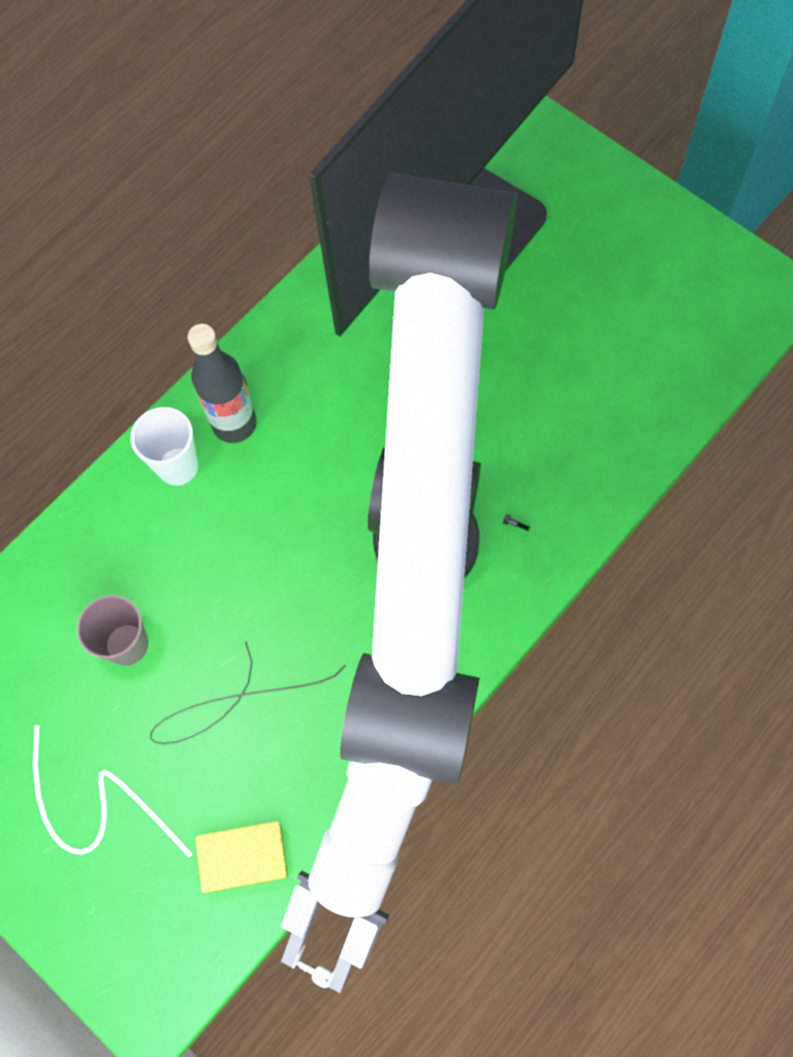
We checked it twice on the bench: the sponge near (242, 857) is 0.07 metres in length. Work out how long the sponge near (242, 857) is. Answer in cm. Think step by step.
Physical size ≈ 7.0 cm (from the question)
There's nothing to calculate: the length is 7.0 cm.
